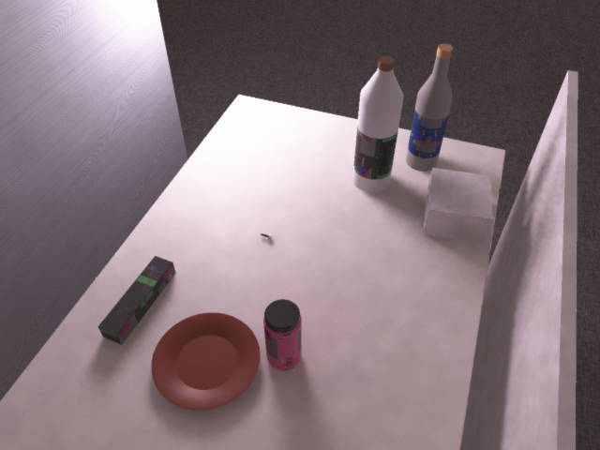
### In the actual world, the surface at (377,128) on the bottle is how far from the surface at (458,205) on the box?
9 inches

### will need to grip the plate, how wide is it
7 inches

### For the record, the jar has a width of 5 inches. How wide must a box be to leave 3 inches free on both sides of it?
11 inches

